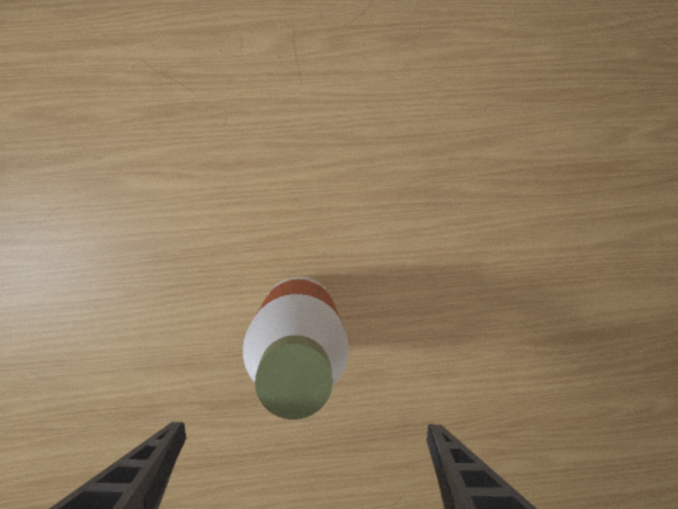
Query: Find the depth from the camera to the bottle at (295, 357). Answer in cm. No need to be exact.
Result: 15 cm.
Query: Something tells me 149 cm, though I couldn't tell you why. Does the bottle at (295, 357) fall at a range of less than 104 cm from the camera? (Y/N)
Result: Y.
